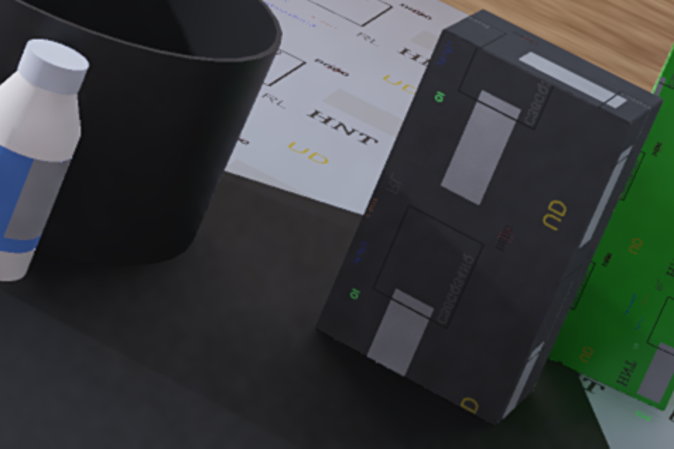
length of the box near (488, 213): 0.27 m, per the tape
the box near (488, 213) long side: 0.27 m.
